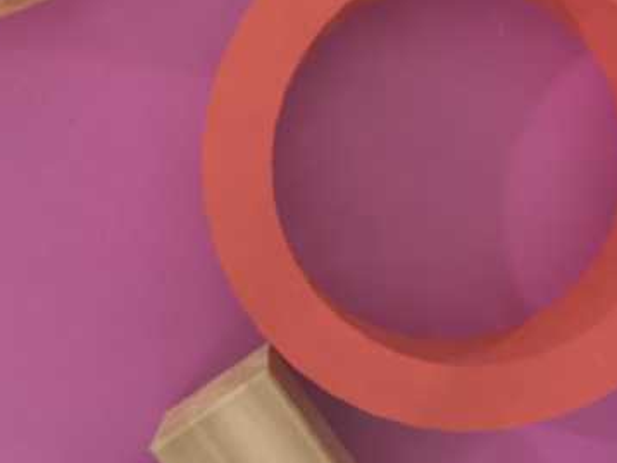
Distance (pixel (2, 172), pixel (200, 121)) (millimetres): 44
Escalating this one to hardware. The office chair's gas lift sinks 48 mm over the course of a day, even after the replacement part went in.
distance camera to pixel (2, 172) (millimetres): 171
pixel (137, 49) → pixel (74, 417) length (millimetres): 81
